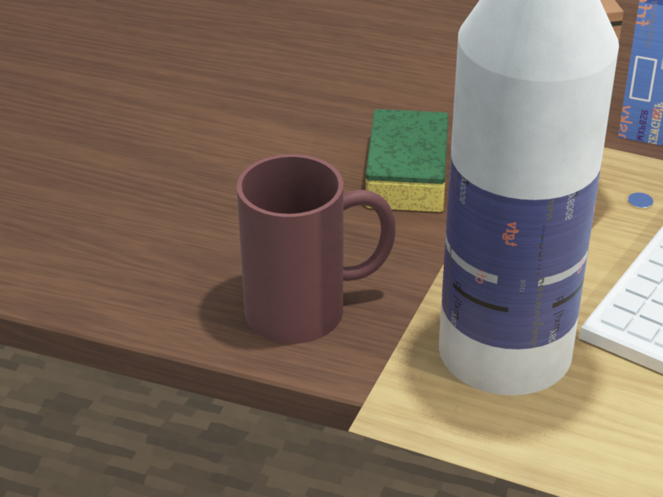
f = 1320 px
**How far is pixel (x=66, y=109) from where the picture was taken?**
1106 mm

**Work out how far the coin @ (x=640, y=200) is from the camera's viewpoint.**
999 mm

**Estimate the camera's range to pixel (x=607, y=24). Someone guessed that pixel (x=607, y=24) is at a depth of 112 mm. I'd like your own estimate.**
715 mm

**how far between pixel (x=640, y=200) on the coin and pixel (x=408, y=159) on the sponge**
179 mm

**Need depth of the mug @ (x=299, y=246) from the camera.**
830 mm

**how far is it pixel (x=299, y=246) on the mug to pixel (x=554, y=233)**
163 mm

